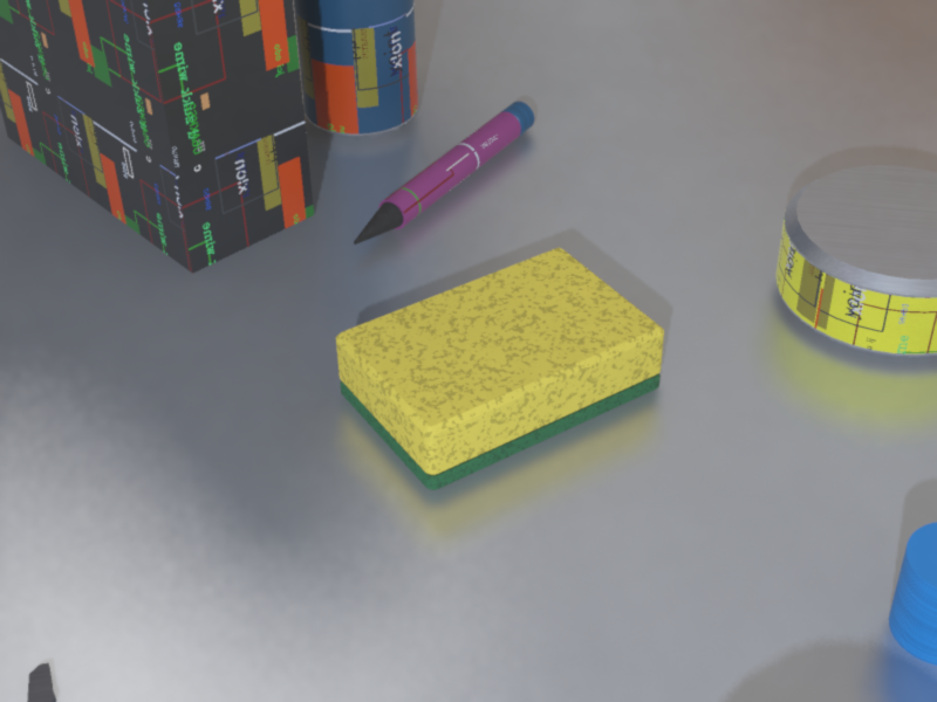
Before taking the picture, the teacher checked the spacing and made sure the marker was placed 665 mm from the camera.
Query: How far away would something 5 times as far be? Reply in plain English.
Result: It works out to 3325 mm.
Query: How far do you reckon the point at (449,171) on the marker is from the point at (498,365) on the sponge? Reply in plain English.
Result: Straight-line distance, the point at (449,171) on the marker to the point at (498,365) on the sponge: 169 mm.
